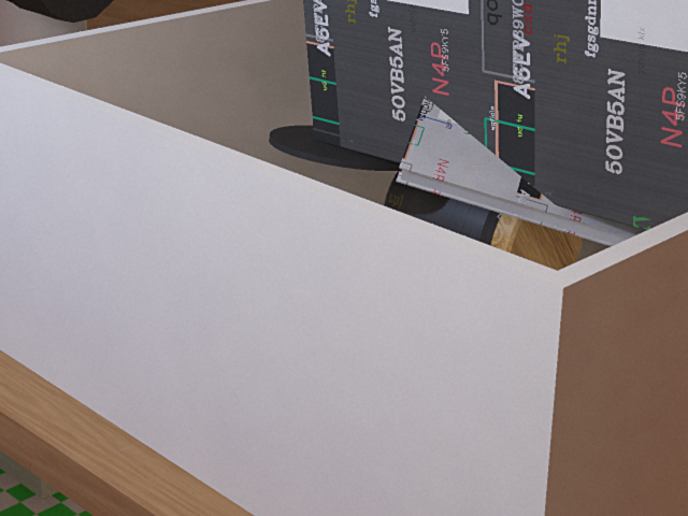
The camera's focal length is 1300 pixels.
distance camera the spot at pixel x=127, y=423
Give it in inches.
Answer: 26.1 in
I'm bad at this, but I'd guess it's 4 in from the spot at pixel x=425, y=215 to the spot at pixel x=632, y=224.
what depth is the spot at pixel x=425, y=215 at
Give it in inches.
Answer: 31.2 in
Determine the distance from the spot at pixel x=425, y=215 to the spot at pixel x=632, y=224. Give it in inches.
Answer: 6.6 in
